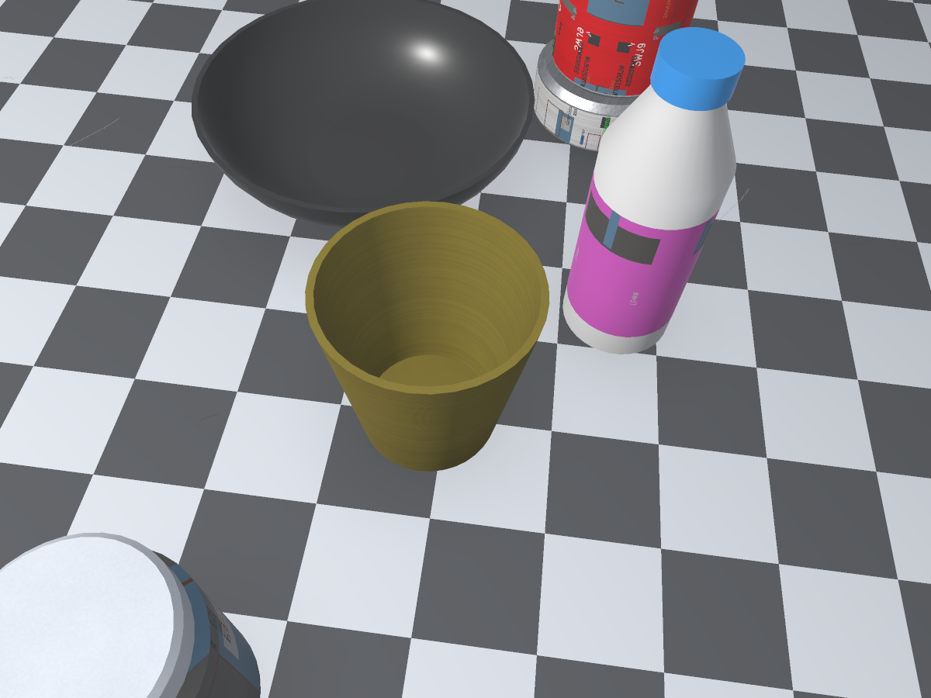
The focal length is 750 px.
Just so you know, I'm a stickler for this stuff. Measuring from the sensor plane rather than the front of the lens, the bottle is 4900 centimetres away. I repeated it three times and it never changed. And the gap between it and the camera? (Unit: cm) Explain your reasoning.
4900 centimetres can't be right, so I'll go by the picture.
True span ≈ 5.2 cm
Endpoints: (596, 163), (716, 216)
Span in the image = √((716 - 596)² + (216 - 163)²) = 131 px
Depth = focal length × true span / span in the image = 750 × 5.2 / 131 = 29.8 cm
